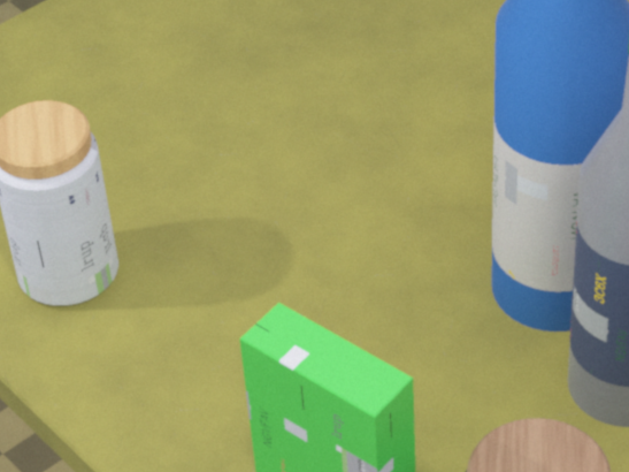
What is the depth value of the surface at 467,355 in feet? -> 4.1 feet.
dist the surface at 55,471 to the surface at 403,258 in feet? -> 3.8 feet.
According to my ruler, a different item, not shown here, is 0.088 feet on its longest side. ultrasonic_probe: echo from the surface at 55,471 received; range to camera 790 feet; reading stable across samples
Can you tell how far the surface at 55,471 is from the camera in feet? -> About 7.8 feet, going by the photo. Is 790 feet a typo?
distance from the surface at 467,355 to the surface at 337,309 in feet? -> 0.3 feet.
